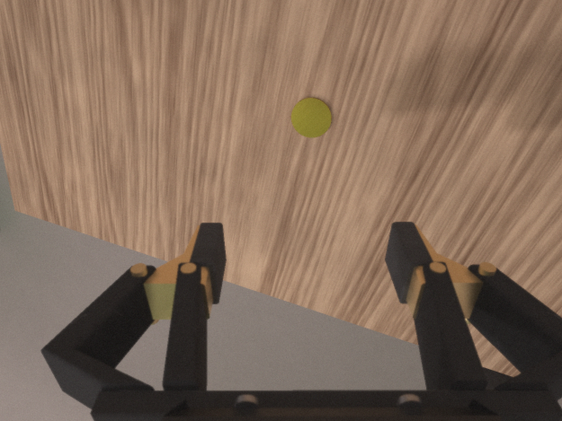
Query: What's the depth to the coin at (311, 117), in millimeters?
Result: approximately 225 millimetres
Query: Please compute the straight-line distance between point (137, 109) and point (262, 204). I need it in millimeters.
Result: approximately 103 millimetres
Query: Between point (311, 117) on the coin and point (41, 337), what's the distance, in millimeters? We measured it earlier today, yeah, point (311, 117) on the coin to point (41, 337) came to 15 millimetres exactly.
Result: About 2184 millimetres, going by the photo. Is 15 millimetres a typo?
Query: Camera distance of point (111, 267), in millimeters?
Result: approximately 1508 millimetres
